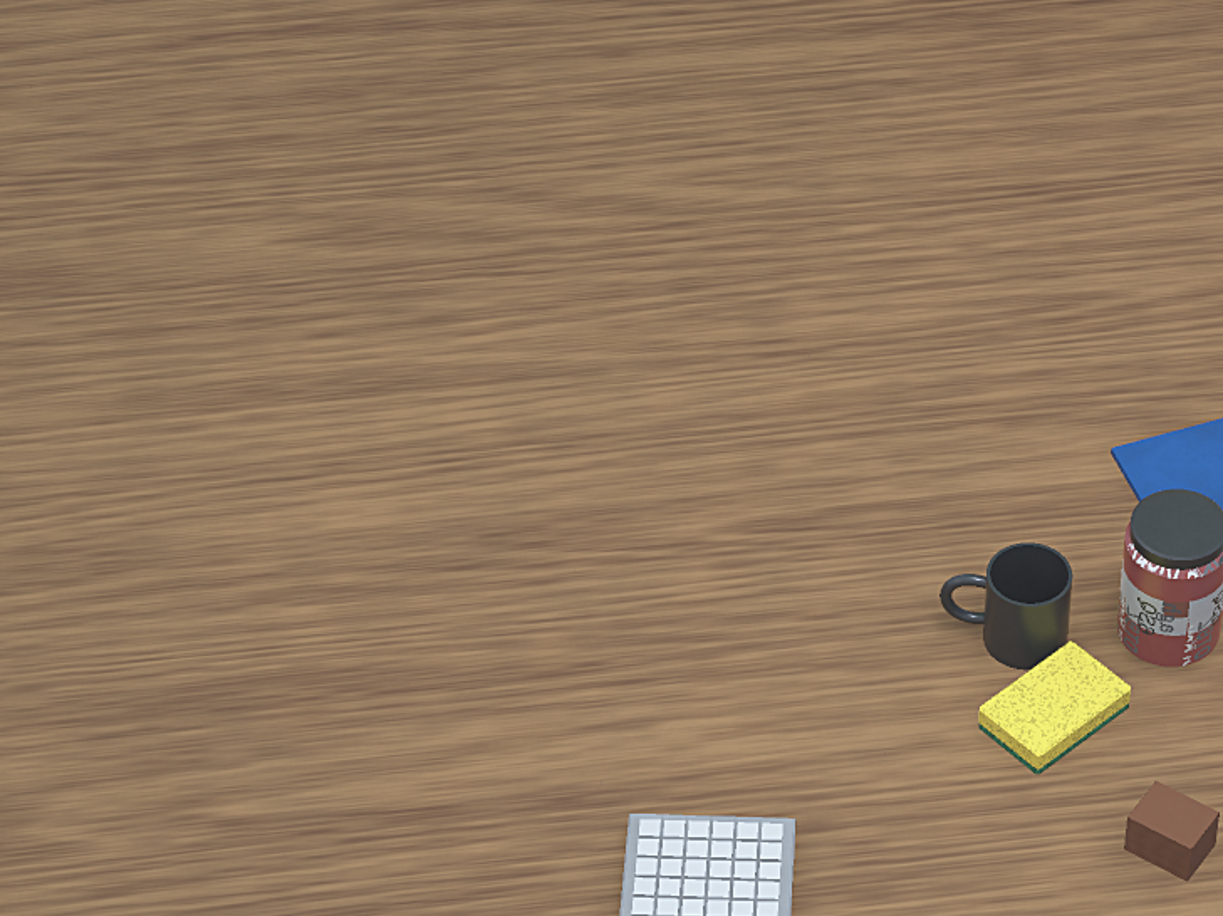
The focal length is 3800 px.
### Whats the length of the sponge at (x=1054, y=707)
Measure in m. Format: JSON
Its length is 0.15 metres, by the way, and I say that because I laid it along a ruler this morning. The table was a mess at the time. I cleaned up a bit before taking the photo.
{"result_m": 0.15}

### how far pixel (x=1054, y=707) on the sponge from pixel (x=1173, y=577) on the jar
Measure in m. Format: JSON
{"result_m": 0.19}

